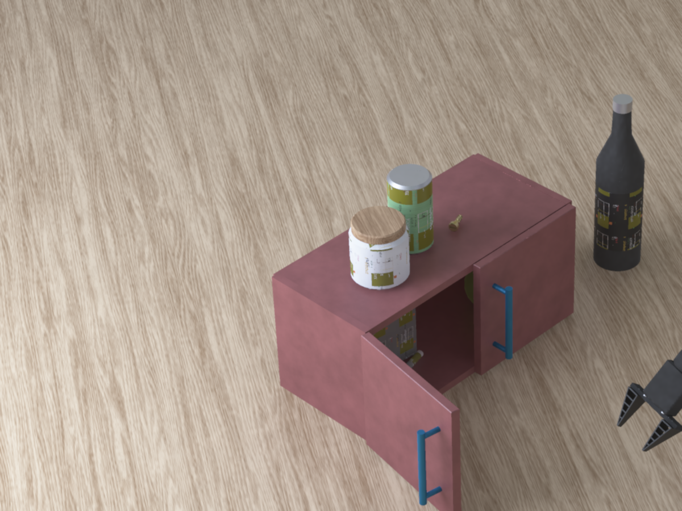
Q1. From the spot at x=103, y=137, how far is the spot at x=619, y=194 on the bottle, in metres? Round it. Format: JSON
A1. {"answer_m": 1}

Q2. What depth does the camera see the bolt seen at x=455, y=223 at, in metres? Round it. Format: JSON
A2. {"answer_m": 3.2}

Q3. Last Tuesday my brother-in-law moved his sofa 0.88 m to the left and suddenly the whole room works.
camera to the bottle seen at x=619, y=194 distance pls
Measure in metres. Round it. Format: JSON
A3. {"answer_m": 3.4}

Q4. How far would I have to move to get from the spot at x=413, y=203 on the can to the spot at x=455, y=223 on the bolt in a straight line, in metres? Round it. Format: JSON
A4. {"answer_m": 0.1}

